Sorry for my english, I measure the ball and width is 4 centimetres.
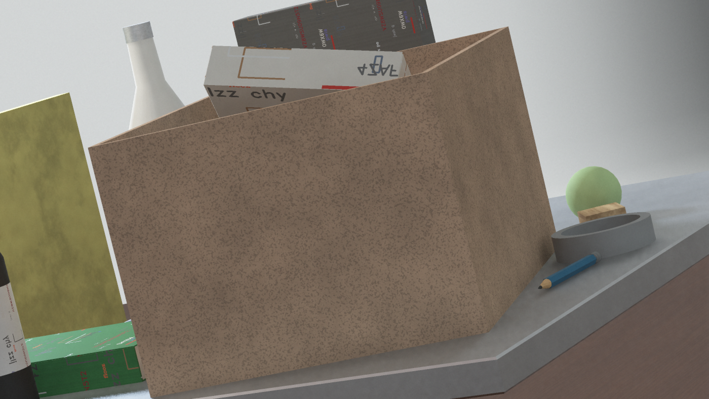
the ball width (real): 4 centimetres.
